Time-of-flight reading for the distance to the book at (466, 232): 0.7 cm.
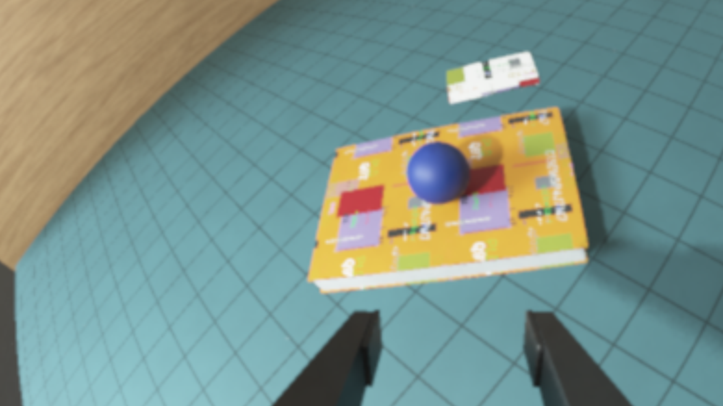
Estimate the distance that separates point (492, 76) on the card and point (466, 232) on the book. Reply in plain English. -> Roughly 19 cm.
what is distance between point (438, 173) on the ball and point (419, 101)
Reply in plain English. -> approx 16.6 cm
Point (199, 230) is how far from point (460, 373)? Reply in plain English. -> Estimated: 30.9 cm.
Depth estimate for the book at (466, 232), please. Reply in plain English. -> That 0.7 cm doesn't fit this picture. I'd estimate 28 cm.
